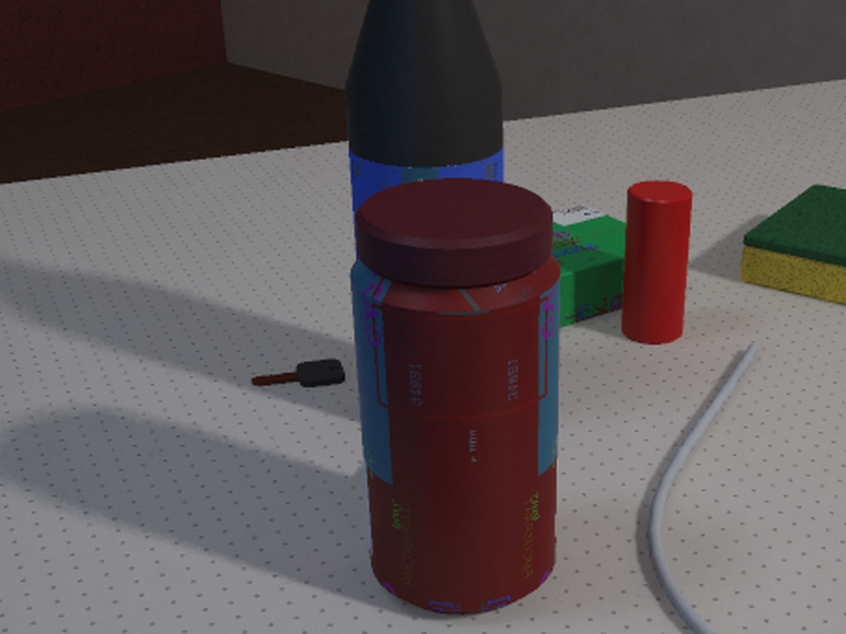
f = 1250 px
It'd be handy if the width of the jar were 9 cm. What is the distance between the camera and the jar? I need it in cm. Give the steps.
Real size ≈ 6.1 cm
Endpoints: (358, 396), (557, 396)
Size in the image = 557 − 358 = 199 px
Depth = focal length × real size / size in the image = 1250 × 6.1 / 199 = 38.3 cm
